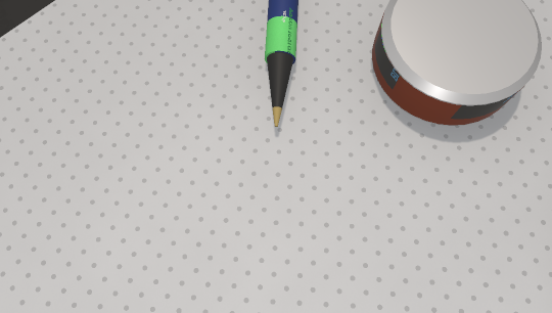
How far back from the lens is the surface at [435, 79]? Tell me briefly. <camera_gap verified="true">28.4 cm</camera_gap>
According to the information above, 28.4 cm.
